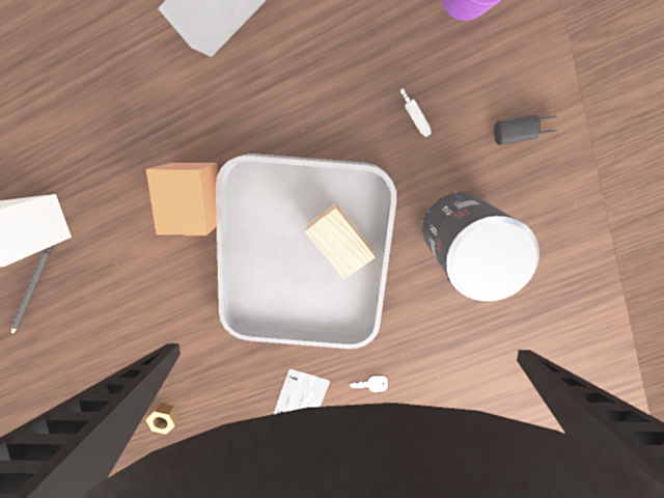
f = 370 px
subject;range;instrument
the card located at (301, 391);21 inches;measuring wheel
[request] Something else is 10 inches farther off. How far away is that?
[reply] 31 inches.
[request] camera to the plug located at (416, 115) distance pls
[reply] 15.7 inches.
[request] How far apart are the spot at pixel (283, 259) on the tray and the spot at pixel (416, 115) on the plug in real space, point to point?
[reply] 8.9 inches.
